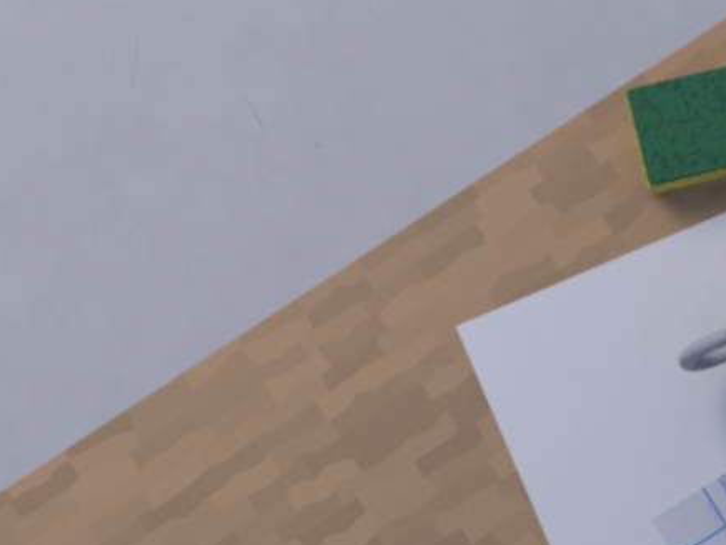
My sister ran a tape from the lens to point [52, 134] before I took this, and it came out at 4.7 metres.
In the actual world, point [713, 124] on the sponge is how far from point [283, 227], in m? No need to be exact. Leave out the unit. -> 1
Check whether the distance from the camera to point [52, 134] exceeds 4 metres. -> yes
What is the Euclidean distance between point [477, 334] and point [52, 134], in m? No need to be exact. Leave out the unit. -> 1
